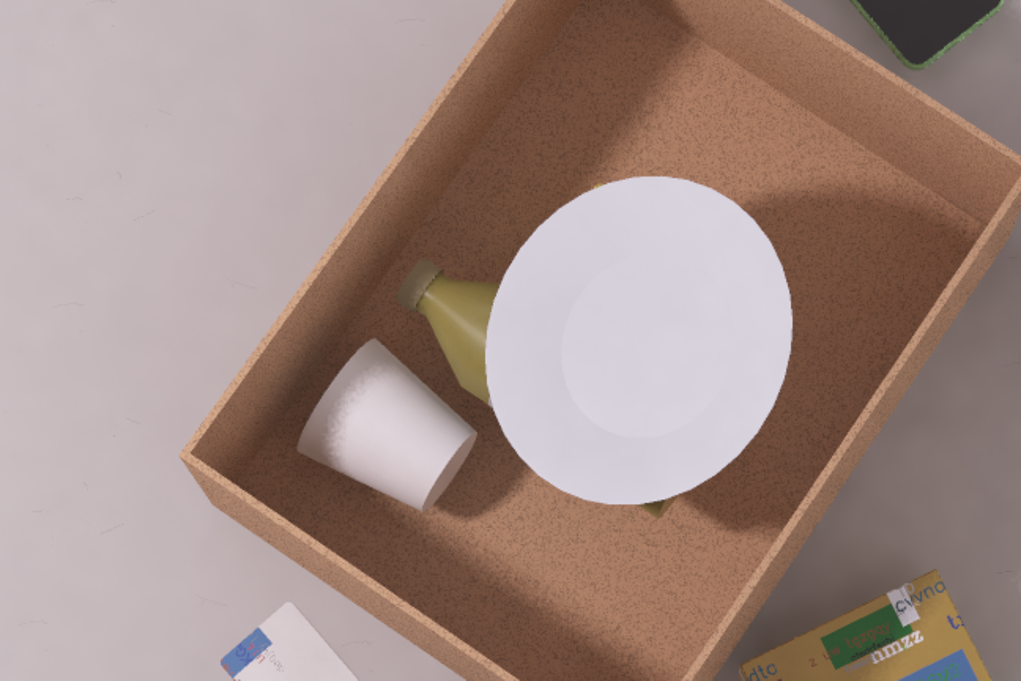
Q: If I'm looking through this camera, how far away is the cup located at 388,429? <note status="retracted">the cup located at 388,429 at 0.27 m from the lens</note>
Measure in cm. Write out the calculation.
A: Actual size ~ 8.6 cm
Edges: (328, 390), (454, 474)
Apparent size = sqrt((454 - 328)**2 + (474 - 390)**2) = 151 px
Focal length ~ 3900 px
Distance from the camera = focal length * actual size / apparent size = 3900 * 8.6 / 151 = 222.1 cm
